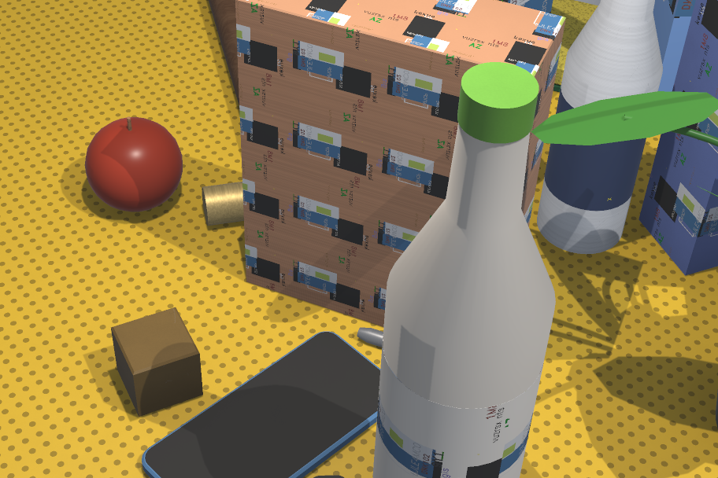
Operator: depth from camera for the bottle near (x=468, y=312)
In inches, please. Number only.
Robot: 20.6
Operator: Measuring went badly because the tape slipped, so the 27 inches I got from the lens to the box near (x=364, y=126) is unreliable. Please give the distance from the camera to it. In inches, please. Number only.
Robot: 27.1
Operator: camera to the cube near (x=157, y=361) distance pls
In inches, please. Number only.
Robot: 28
